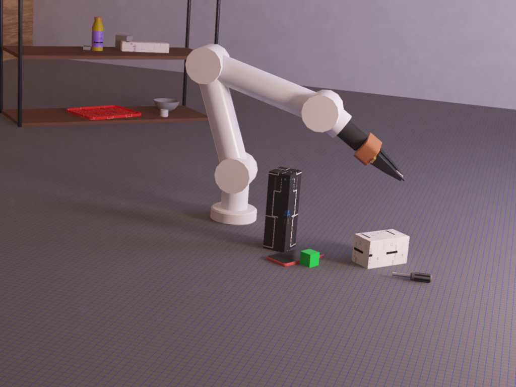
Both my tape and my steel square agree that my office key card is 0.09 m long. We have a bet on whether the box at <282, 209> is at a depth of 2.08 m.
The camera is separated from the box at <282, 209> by 2.43 m.
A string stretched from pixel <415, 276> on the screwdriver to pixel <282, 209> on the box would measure 0.38 m.
